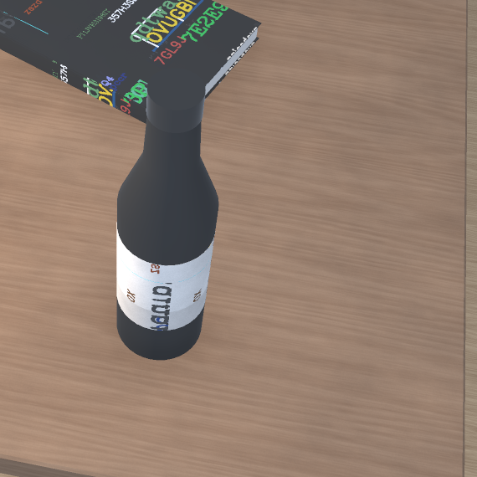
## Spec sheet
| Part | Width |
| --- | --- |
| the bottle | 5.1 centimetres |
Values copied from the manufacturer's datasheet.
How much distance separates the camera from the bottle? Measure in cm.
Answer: Around 48.5 cm.
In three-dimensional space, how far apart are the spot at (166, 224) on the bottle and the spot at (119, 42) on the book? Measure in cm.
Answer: Around 28.3 cm.
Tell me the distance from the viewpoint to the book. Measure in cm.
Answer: Around 72.7 cm.
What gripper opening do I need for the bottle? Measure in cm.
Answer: 5.1 cm.
